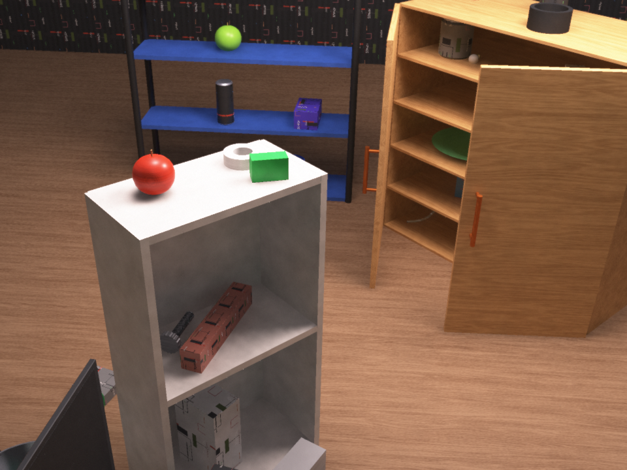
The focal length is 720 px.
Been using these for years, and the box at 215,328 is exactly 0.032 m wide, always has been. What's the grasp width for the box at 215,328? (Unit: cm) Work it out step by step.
Physical size ≈ 3.2 cm, as given
No estimate is needed, so the answer is 3.2 cm.
